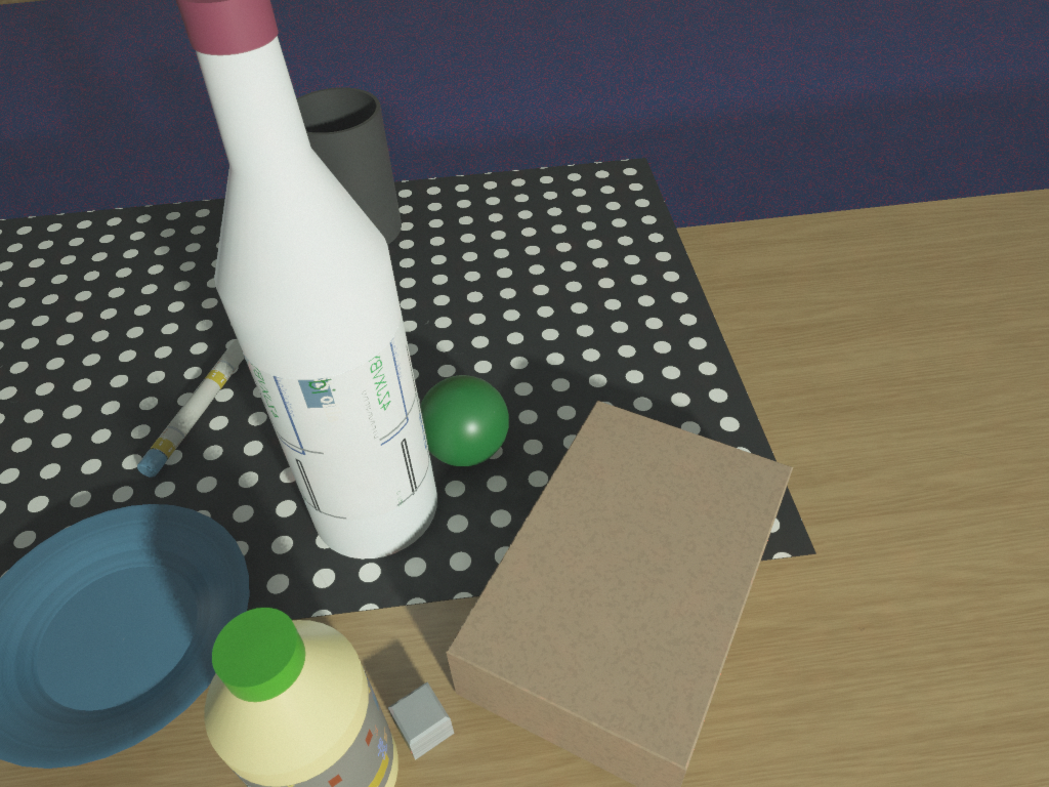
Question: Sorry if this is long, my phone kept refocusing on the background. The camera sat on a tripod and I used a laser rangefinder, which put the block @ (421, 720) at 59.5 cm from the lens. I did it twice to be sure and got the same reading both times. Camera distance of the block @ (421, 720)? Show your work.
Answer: Distance from the camera ~ 59.5 cm (from the question)
So the depth is 59.5 cm.
